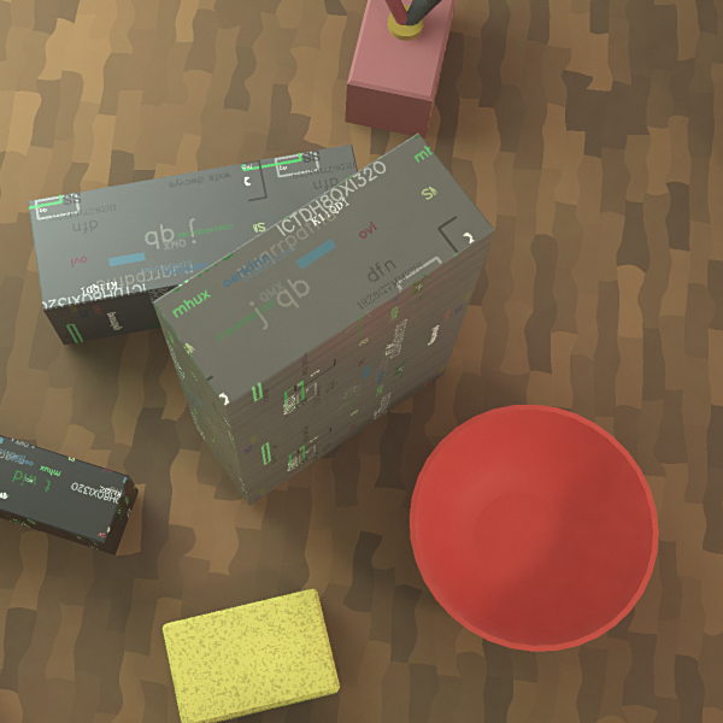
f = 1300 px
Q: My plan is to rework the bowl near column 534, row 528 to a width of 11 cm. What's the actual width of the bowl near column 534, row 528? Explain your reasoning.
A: Distance from the camera ≈ 71.8 cm
Opposite edges: (410, 528), (657, 528)
Apparent size = 657 - 410 = 247 px
True size = distance from the camera * apparent size / focal length = 71.8 * 247 / 1300 = 13.6 cm
